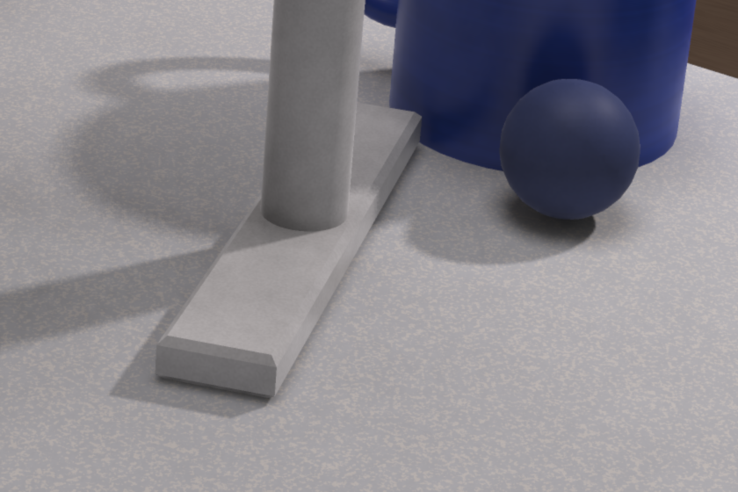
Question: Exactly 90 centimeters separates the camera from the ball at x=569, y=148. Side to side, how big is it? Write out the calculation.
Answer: Depth = 90.0 cm (your figure)
Edges: (505, 174), (634, 123)
Size in pixels = sqrt((634 - 505)**2 + (174 - 123)**2) = 139 px
Focal length ~ 2360 px
Actual size = depth * size in pixels / focal length = 90.0 * 139 / 2360 = 5.3 cm
